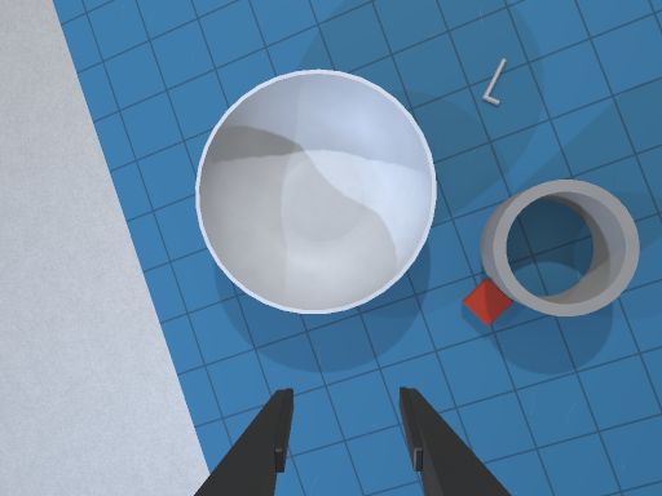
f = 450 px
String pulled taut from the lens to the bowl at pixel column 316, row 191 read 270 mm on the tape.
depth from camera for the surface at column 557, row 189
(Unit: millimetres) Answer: 220 mm
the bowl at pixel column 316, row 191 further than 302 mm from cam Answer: No
